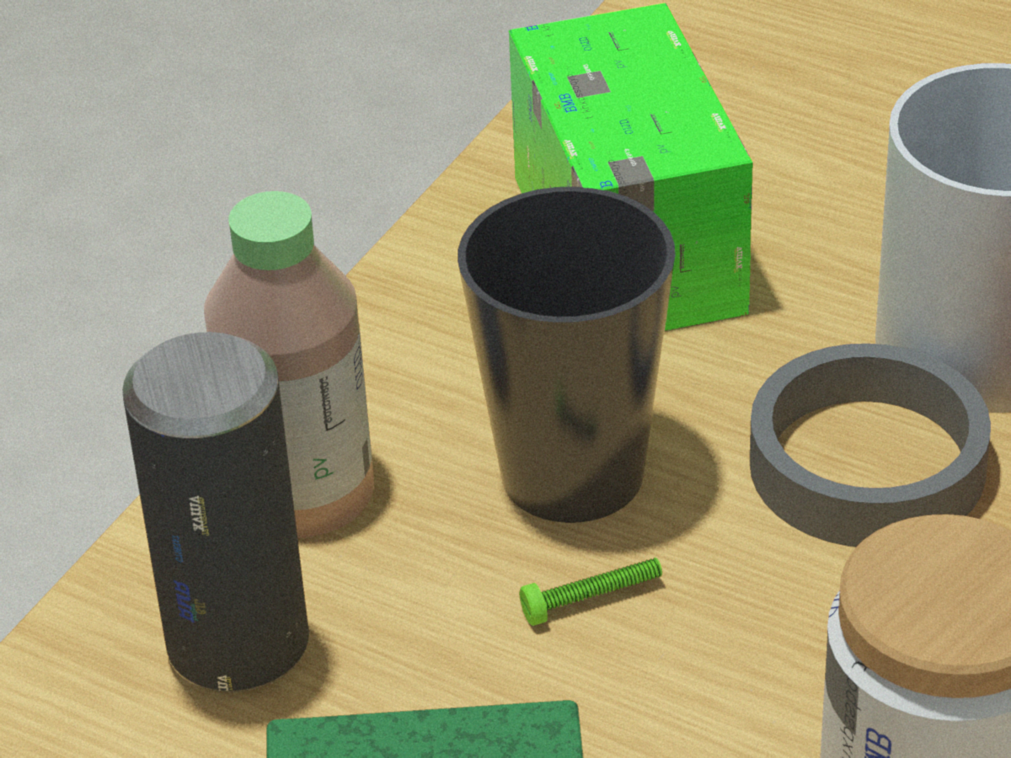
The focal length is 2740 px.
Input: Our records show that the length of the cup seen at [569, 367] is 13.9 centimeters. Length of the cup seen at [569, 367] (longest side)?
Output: 13.9 centimeters.
